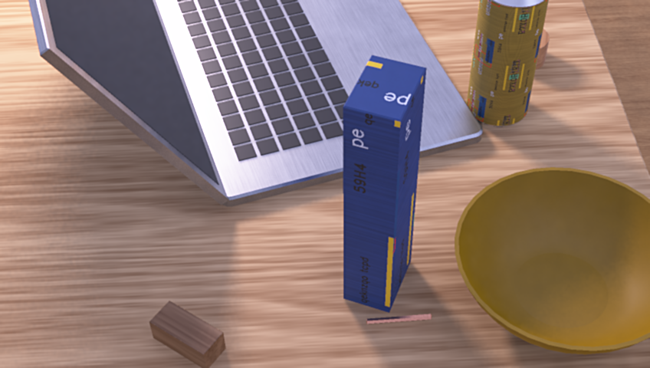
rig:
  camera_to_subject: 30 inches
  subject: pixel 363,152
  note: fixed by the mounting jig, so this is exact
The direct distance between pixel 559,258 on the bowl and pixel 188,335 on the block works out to 14.4 inches.
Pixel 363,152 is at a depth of 30 inches.
